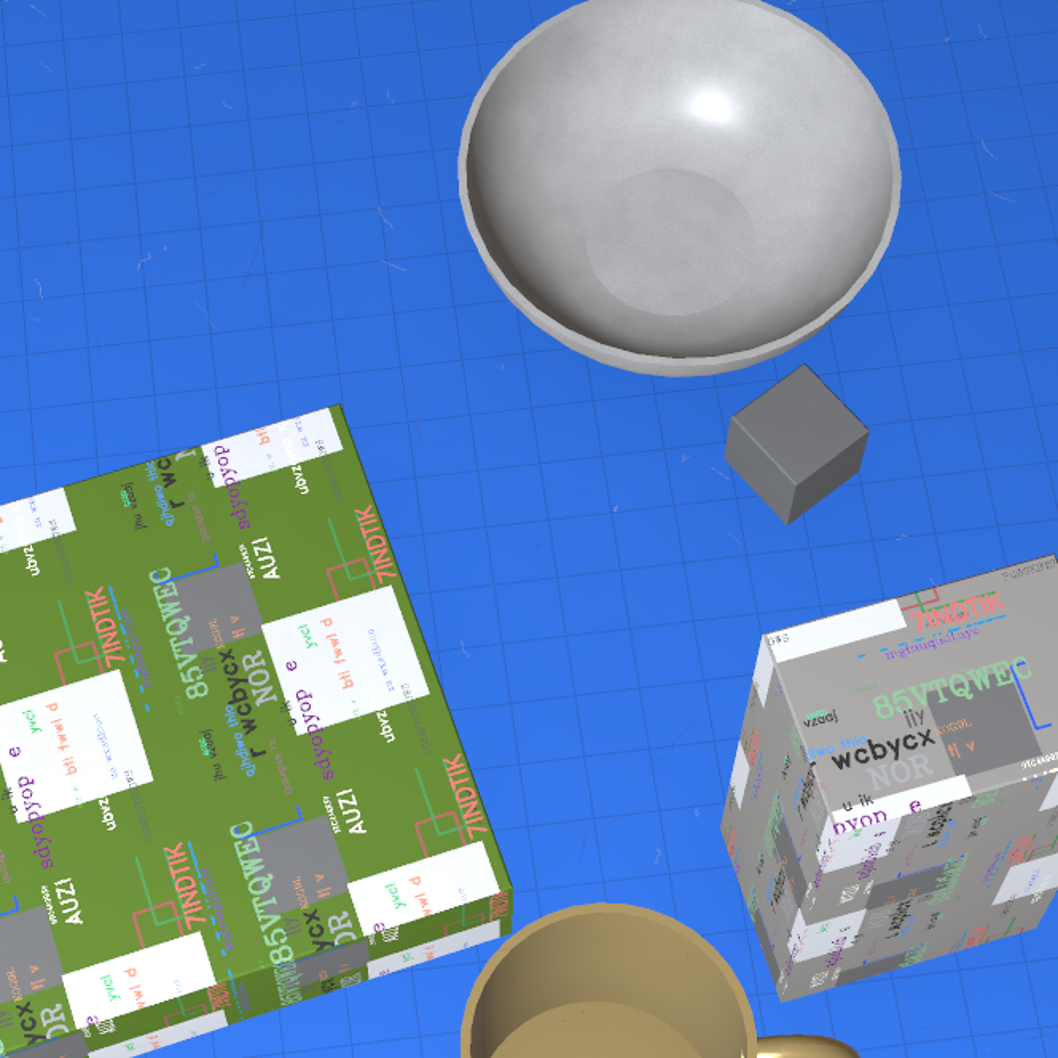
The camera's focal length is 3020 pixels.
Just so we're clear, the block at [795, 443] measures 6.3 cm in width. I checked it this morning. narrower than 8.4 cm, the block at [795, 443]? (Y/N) Y
